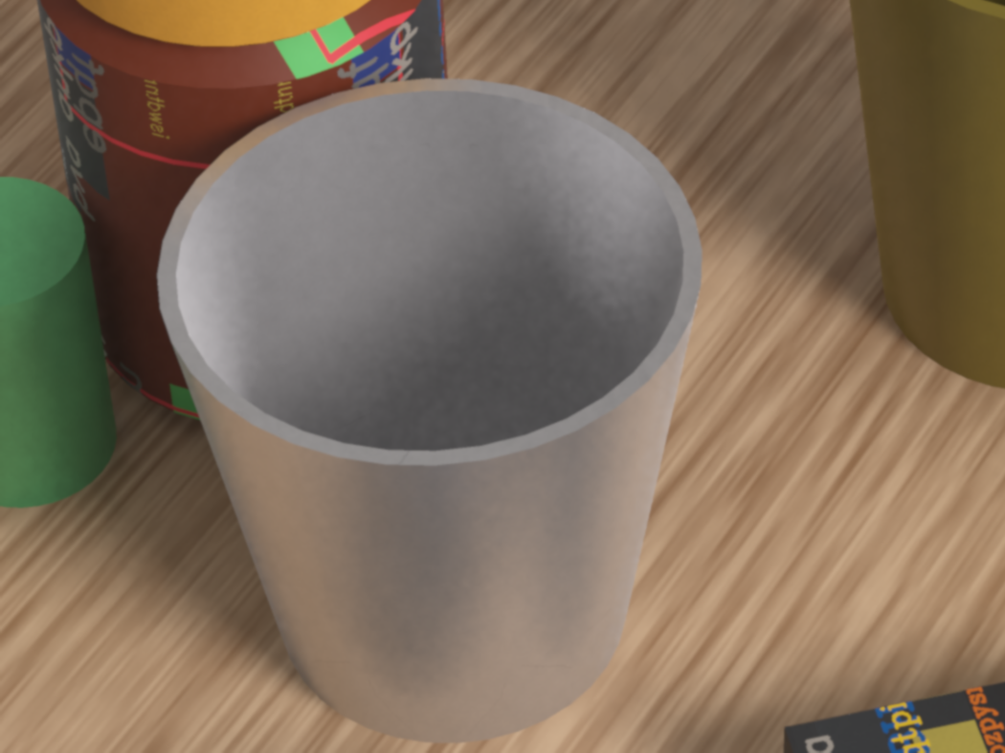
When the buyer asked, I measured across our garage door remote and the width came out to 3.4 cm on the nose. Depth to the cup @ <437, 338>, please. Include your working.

Physical span ≈ 8.2 cm
Opposite edges: (226, 487), (694, 312)
Apparent span = √((694 − 226)² + (487 − 312)²) = 500 px
Focal length ≈ 3840 px
Distance from the camera = focal length × physical span / apparent span = 3840 × 8.2 / 500 = 63.0 cm
